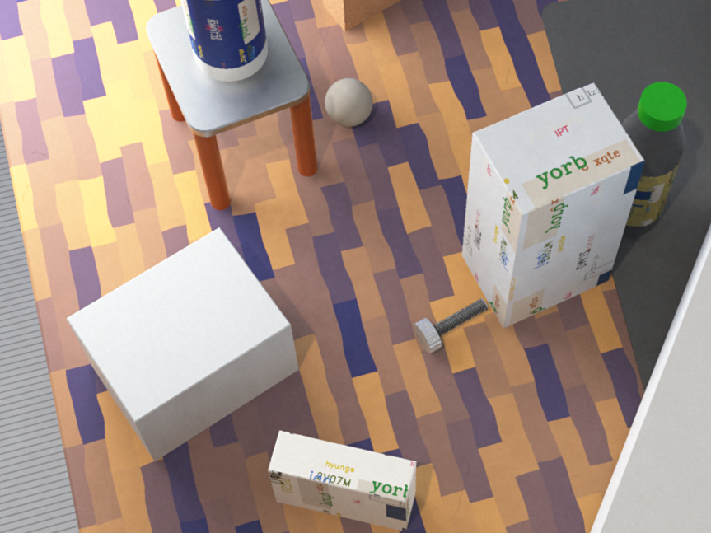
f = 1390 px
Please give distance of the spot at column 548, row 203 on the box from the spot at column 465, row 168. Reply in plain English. About 0.215 m, straight-line.
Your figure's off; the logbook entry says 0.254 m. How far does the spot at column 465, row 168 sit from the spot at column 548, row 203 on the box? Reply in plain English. 0.254 m
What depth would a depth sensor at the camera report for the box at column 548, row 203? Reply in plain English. It's 0.987 m away.
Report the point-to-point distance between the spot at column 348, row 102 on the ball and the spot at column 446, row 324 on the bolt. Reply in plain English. 0.222 m
